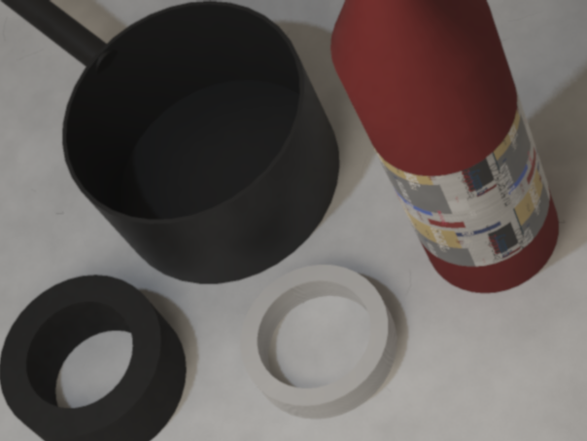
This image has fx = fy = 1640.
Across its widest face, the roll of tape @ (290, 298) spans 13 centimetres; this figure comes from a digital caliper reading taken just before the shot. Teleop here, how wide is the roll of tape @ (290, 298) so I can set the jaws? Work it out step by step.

Physical size ≈ 13.0 cm (your figure)
There's nothing to calculate: the width is 13.0 cm.
